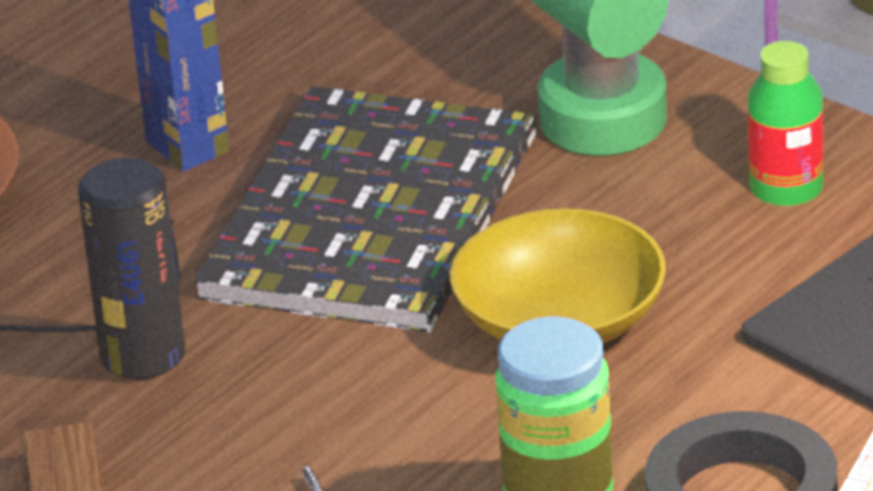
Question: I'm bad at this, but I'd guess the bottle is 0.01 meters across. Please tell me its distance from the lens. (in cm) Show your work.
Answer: True span ~ 4.7 cm
Opposite edges: (748, 123), (822, 123)
Apparent span = 822 - 748 = 74 px
Focal length ~ 4510 px
Depth = focal length * true span / apparent span = 4510 * 4.7 / 74 = 286.4 cm
